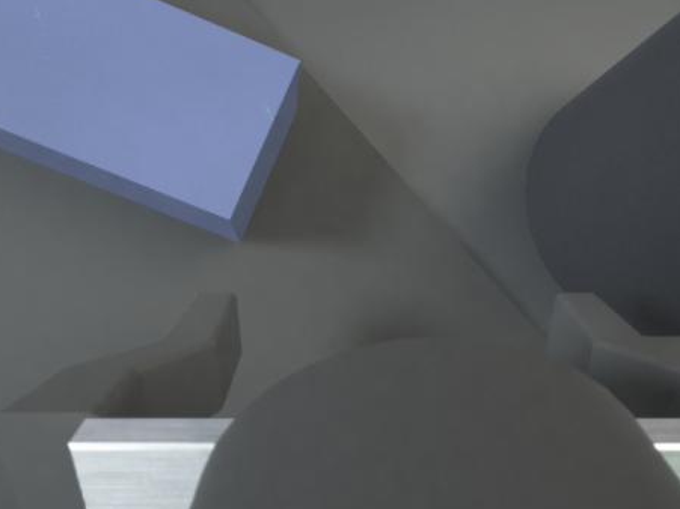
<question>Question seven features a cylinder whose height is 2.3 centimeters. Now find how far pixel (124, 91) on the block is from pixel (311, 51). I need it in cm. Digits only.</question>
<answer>6.7</answer>
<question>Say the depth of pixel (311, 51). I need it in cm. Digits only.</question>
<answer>17.1</answer>
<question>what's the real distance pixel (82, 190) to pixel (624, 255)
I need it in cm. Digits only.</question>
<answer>15.2</answer>
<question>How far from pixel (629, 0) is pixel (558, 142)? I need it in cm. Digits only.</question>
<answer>8</answer>
